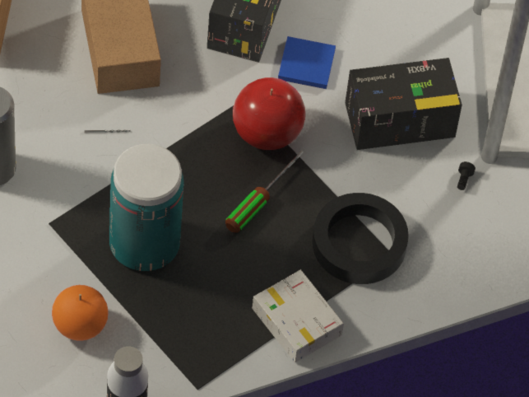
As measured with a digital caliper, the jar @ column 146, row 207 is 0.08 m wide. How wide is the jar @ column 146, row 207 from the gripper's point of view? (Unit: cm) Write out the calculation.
True span = 8.0 cm (your figure)
Answer: 8.0 cm
